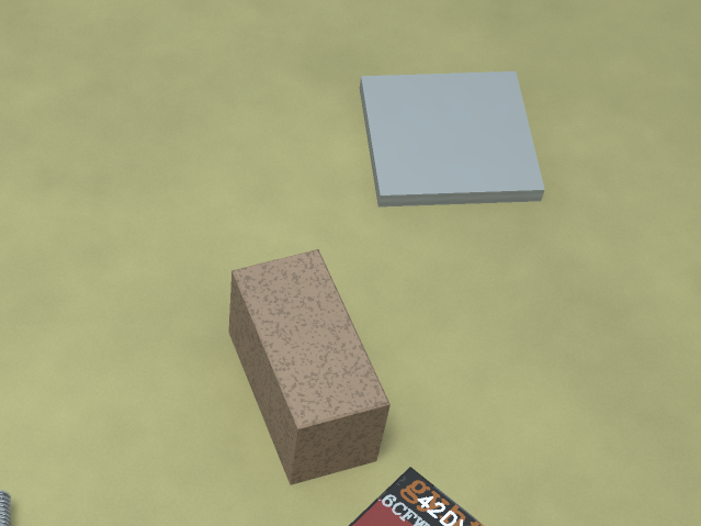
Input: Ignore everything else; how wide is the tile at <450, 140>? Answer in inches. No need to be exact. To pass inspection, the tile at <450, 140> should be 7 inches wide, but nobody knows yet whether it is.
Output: 3 inches.
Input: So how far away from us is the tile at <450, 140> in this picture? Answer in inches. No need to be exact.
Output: 23 inches.
